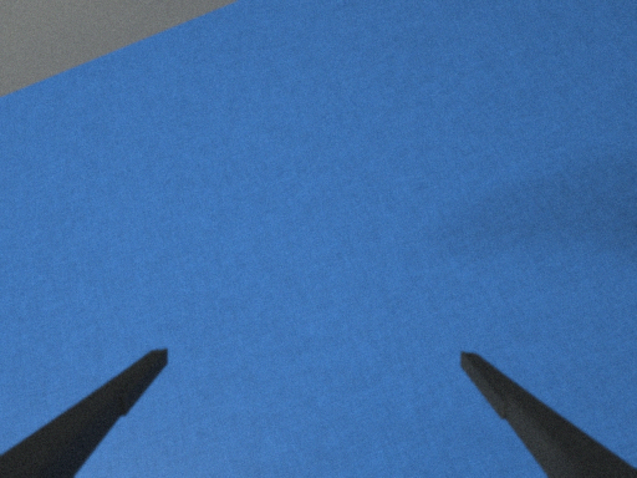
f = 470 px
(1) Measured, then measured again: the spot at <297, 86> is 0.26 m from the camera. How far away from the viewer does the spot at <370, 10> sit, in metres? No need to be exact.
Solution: The spot at <370, 10> sits 0.27 m from the camera.
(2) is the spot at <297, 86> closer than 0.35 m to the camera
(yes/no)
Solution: Yes
